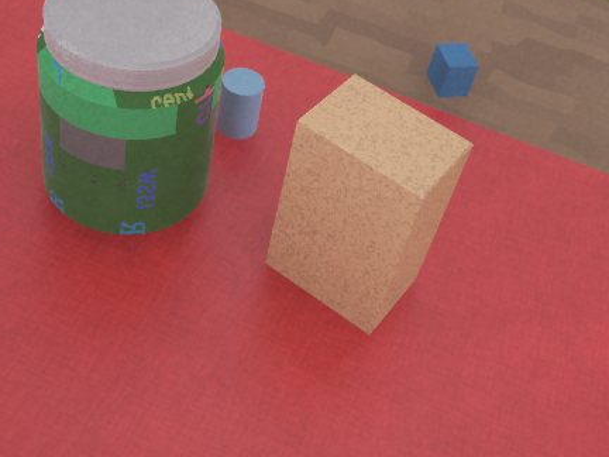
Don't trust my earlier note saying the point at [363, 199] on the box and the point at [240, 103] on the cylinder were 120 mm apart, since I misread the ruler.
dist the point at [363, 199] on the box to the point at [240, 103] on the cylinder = 128 mm
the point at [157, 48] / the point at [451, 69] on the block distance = 225 mm
